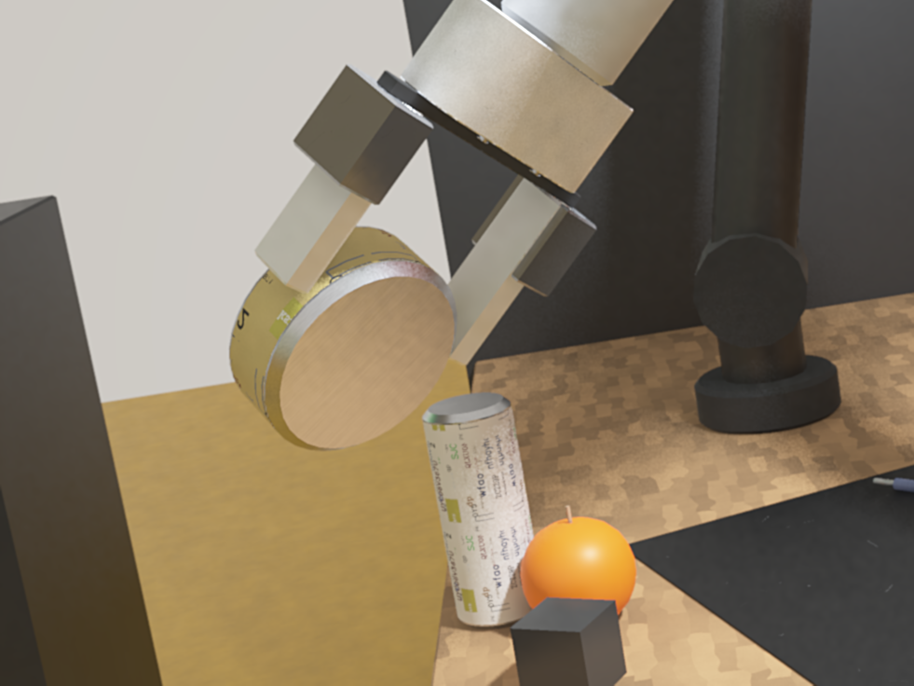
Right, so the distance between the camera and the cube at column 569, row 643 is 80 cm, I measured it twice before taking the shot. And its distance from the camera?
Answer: 80 cm from the camera.
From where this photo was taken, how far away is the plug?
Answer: The camera is 101.9 cm from the plug.
